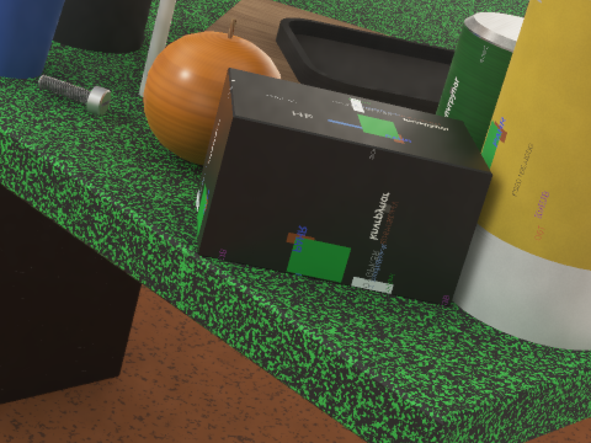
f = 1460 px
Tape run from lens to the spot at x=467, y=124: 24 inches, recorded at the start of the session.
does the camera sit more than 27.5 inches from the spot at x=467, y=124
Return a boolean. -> False
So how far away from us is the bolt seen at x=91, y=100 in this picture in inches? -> 25.7
